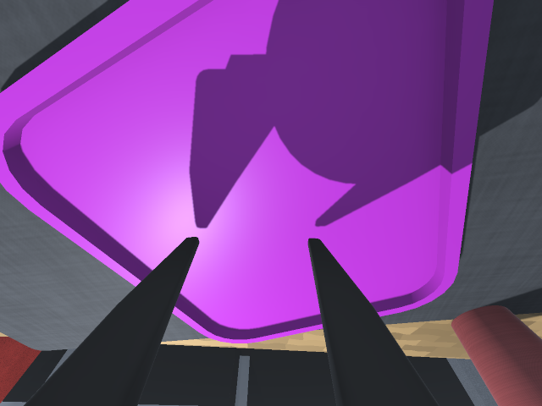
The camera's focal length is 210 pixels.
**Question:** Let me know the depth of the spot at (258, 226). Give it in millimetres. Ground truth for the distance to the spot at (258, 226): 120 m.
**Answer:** I think there's been a mix-up: it looks like 117mm, not 120 m.

